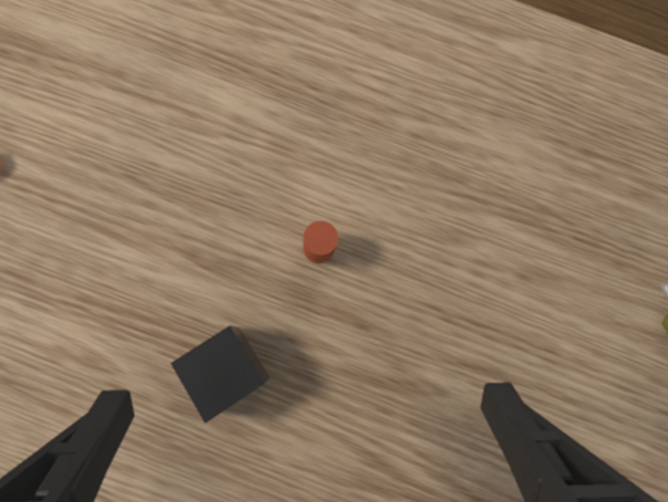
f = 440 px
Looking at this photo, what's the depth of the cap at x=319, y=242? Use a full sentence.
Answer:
The distance between the lens and the cap at x=319, y=242 is 0.218m.
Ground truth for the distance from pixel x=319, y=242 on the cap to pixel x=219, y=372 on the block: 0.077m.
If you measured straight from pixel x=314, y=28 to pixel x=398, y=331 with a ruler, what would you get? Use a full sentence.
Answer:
In the real scene, pixel x=314, y=28 and pixel x=398, y=331 are separated by 0.19m, point to point.
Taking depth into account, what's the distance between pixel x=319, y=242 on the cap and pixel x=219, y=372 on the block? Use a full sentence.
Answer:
The vector from pixel x=319, y=242 on the cap to pixel x=219, y=372 on the block has a length of 0.077m.
